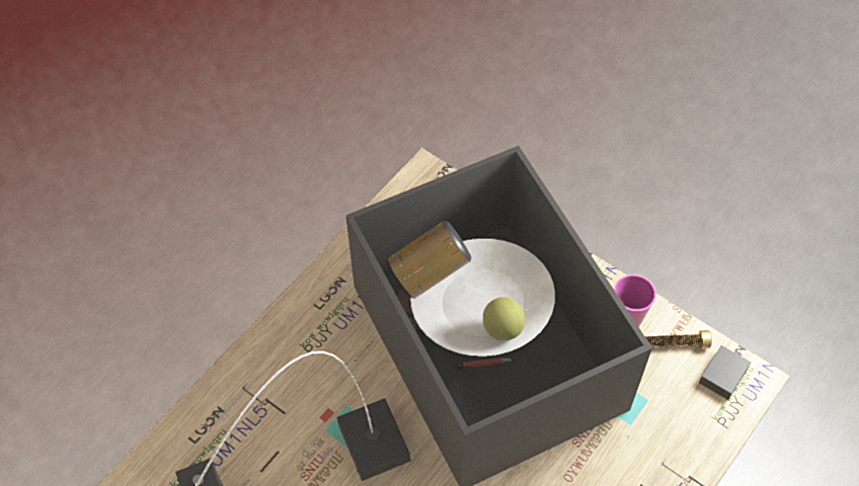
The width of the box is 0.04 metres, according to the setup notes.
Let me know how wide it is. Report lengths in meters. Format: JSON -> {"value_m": 0.04}
